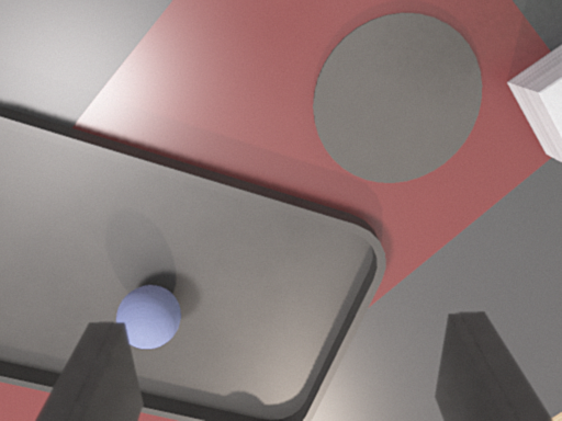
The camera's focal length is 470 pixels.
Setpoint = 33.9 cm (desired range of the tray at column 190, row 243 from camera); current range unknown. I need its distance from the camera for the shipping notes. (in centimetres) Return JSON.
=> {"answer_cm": 32.4}
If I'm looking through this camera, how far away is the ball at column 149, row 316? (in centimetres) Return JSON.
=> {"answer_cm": 30.2}
